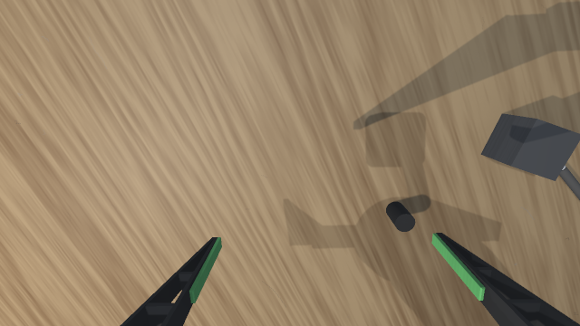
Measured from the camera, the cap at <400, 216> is 242 mm away.
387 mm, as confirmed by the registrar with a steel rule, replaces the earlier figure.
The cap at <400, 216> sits 387 mm from the camera.
